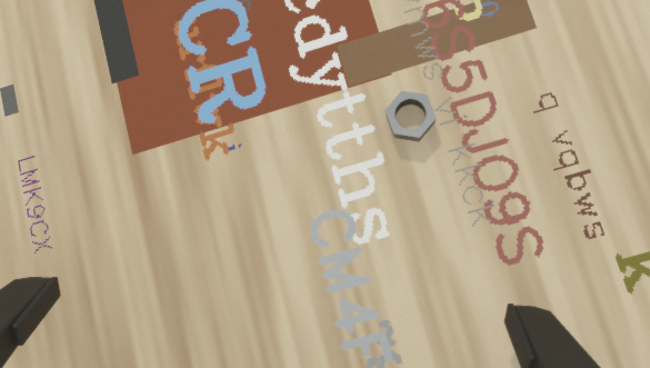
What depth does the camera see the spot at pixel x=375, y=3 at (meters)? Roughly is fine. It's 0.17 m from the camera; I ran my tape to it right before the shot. 0.17 m
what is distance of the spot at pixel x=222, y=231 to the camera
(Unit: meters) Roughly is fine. 0.17 m
